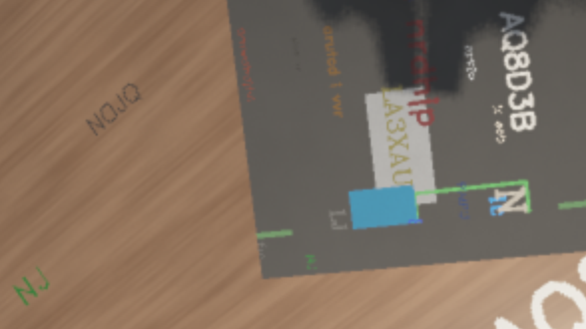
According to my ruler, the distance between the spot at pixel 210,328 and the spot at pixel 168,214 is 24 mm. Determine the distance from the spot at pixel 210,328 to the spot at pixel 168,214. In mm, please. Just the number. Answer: 24
